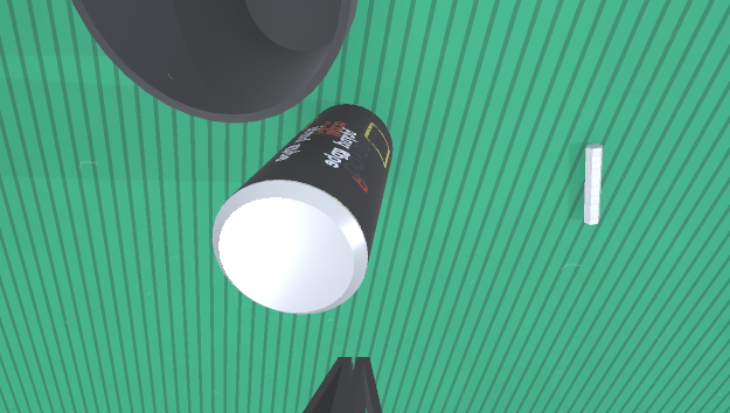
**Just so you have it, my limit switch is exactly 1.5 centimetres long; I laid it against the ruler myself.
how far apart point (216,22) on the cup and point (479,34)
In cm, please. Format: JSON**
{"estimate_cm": 13.3}

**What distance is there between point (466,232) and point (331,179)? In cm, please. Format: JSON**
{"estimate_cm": 15.8}

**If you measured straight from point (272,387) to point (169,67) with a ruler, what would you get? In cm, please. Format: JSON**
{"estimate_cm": 29.1}

